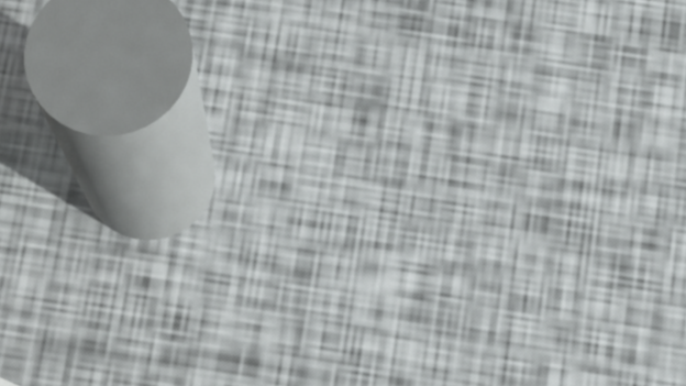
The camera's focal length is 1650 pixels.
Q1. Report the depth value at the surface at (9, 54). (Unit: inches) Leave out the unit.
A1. 15.3

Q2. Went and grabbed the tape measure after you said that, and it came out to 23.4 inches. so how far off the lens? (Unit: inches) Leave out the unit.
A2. 23.4

